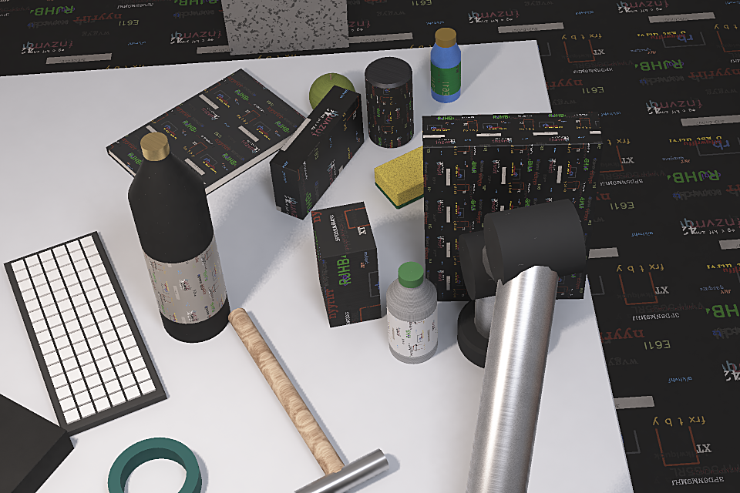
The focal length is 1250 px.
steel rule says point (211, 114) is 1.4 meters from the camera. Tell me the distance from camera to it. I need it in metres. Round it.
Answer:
1.4 meters
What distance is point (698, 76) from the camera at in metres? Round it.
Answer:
approx. 2.2 meters
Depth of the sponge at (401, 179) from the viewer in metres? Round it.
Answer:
approx. 1.3 meters
